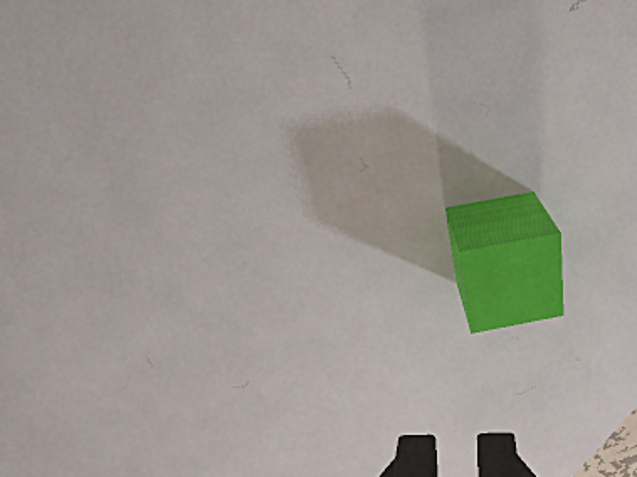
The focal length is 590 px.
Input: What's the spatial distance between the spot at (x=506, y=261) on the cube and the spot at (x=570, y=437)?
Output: Approximately 12 centimetres
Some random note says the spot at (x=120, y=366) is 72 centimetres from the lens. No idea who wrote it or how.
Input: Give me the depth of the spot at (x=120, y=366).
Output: Approximately 22.2 centimetres
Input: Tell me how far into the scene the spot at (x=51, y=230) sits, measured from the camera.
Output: Approximately 19.8 centimetres
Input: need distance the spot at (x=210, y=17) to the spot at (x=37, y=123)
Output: Approximately 5.6 centimetres
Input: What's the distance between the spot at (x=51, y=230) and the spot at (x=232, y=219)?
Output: Approximately 5.2 centimetres
